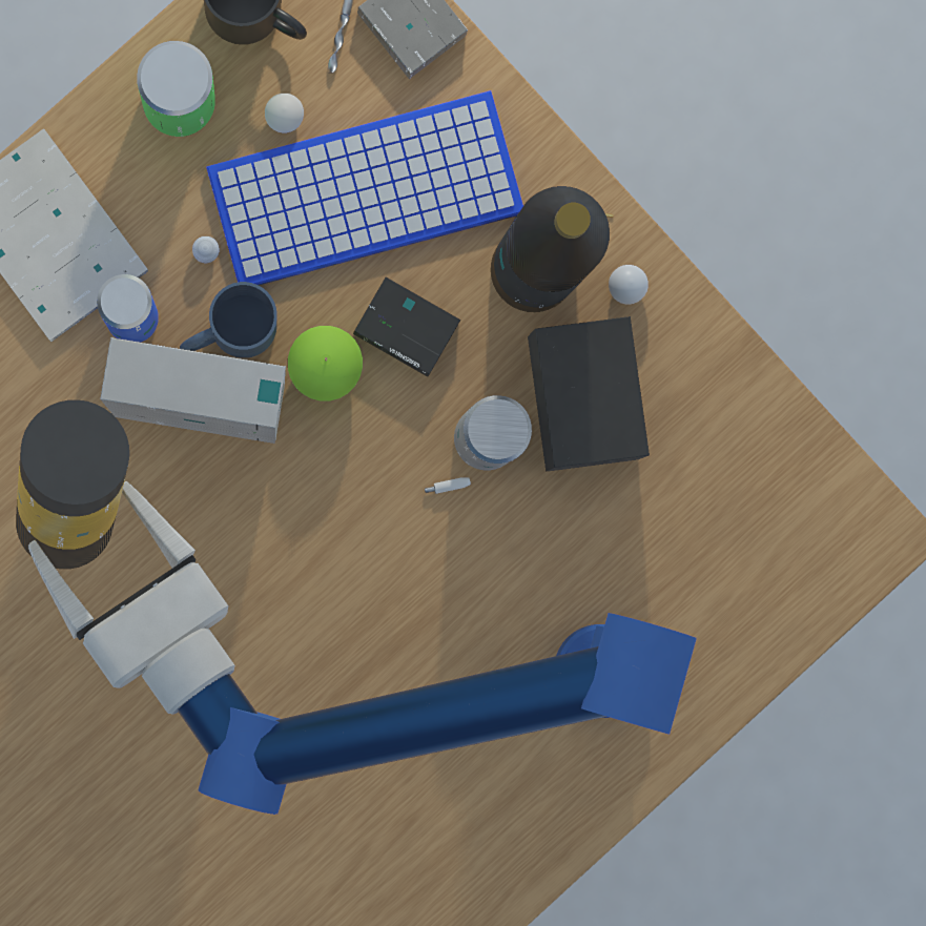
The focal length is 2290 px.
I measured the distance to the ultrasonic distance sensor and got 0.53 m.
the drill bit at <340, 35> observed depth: 2.35 m
